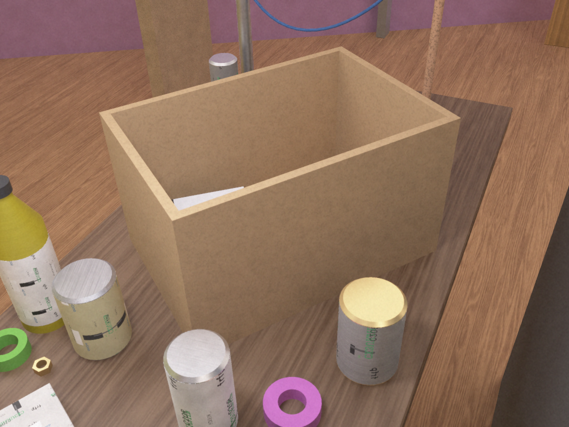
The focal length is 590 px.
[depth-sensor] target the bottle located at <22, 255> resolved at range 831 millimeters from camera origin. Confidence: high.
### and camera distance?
831 millimeters

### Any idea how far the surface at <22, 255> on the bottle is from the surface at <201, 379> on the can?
340 millimeters

